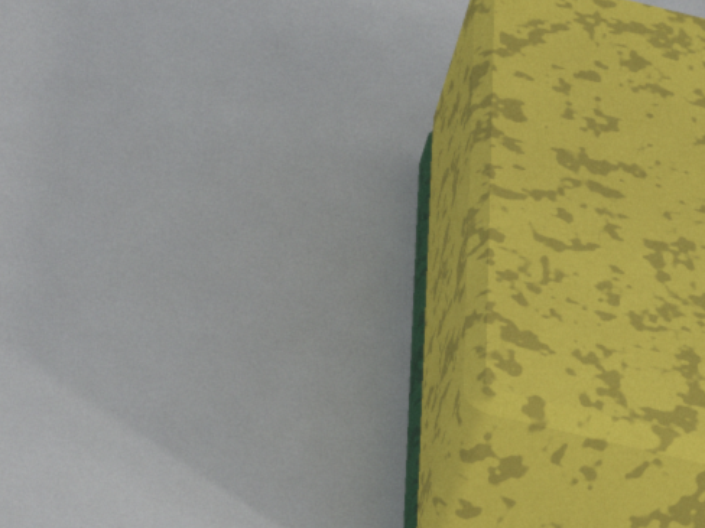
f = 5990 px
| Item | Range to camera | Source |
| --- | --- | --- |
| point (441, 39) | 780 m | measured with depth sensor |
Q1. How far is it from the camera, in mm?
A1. I think there's been a mix-up: it looks like 784 mm, not 780 m.

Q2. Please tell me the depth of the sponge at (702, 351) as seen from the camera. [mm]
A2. ~679 mm

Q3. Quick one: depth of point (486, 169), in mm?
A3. ~701 mm

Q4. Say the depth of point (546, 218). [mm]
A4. ~694 mm

